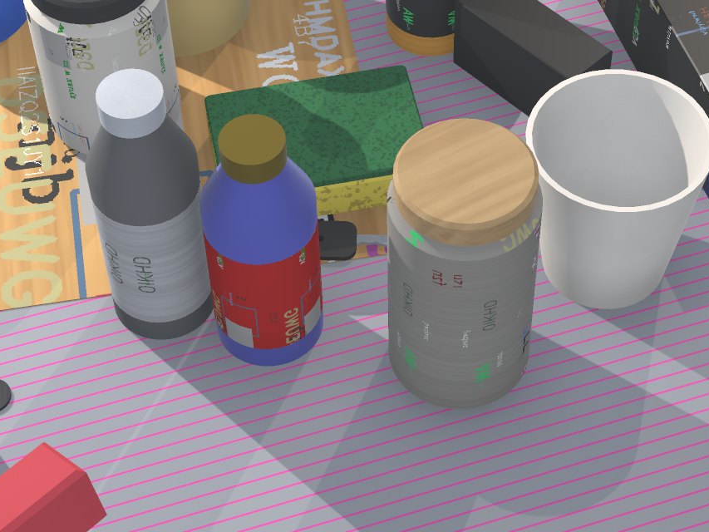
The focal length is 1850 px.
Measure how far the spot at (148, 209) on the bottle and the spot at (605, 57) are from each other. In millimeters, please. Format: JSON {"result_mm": 272}
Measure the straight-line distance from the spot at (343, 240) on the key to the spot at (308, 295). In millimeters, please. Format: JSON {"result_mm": 78}
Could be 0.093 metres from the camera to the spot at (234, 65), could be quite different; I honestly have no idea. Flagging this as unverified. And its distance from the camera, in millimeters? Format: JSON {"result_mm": 1039}
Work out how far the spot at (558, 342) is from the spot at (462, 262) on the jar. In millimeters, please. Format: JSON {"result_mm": 140}
